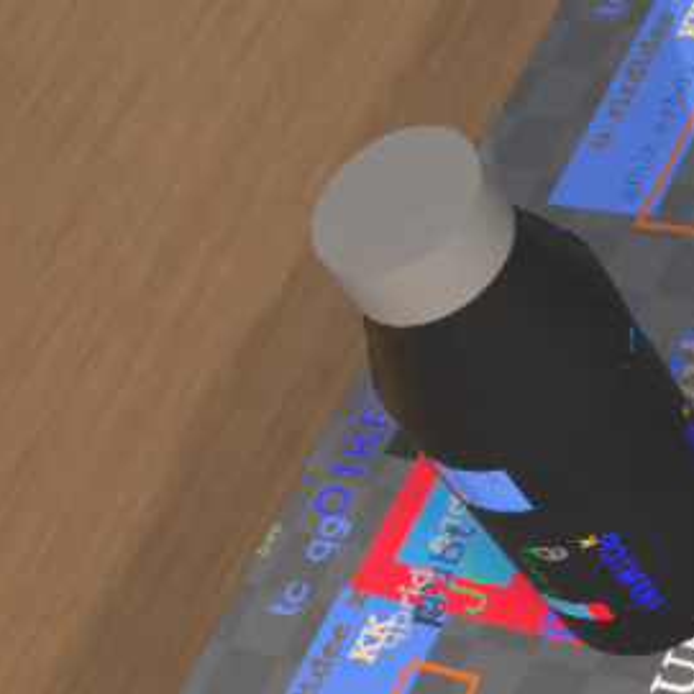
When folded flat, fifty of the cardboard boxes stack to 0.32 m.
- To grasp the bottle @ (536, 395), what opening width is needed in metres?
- approx. 0.04 m
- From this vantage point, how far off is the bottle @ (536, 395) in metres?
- approx. 0.36 m
